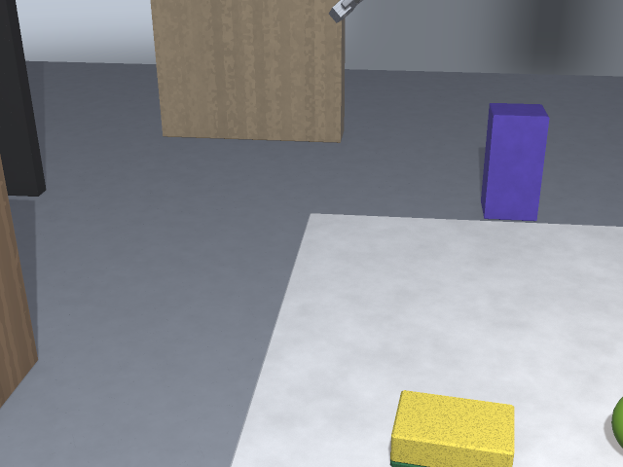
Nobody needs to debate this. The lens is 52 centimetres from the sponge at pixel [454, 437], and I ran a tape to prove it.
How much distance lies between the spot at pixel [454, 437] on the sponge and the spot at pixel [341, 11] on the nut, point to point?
It comes to 34.4 centimetres.
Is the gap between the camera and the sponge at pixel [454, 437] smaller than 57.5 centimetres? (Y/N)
Y.
